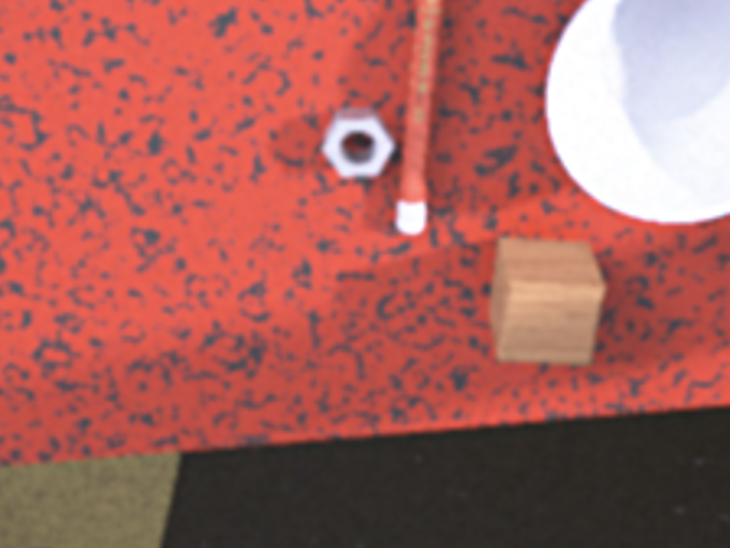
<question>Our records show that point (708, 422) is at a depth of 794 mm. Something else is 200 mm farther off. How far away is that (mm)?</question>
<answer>That comes to 994 mm.</answer>
